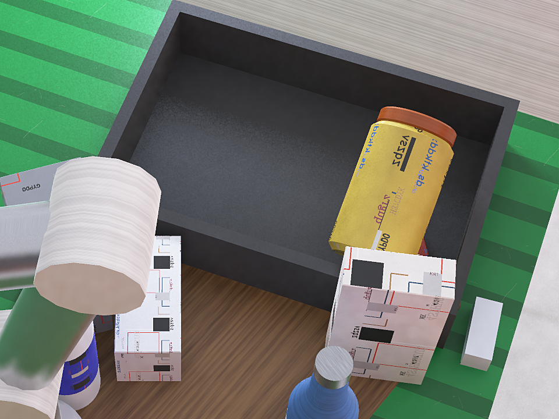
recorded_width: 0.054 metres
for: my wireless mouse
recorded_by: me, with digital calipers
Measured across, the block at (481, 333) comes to 0.028 metres.
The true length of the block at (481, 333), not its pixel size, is 0.068 metres.
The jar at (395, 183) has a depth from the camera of 1.26 metres.
